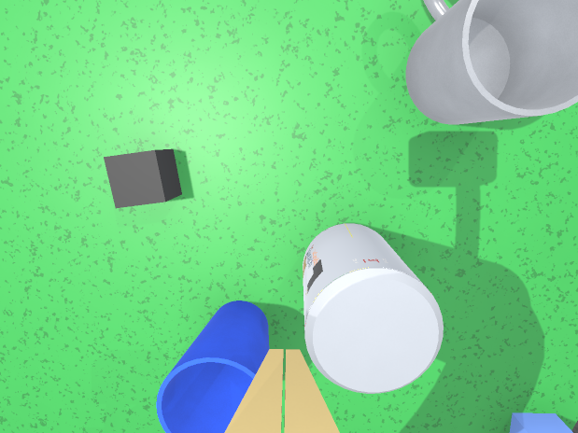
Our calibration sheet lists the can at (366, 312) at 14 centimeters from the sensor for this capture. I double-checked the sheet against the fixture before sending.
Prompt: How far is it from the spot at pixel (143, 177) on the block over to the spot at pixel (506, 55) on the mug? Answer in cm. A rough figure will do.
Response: 21 centimeters

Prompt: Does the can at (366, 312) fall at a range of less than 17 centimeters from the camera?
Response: yep

